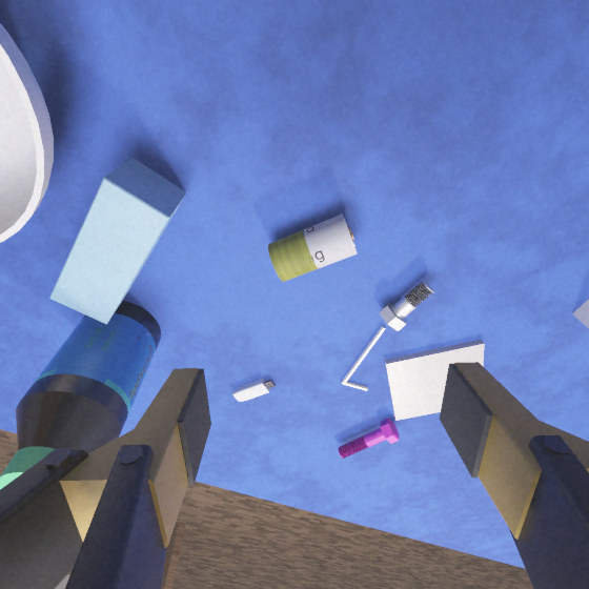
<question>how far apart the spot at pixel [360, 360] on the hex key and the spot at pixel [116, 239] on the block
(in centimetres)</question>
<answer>20.1 centimetres</answer>
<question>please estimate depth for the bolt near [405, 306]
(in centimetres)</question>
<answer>24.5 centimetres</answer>
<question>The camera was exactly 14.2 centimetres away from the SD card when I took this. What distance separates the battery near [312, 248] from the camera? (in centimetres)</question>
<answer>20.5 centimetres</answer>
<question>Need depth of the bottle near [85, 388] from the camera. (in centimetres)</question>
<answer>18.9 centimetres</answer>
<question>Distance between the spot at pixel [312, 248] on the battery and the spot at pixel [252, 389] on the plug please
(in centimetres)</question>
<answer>15.2 centimetres</answer>
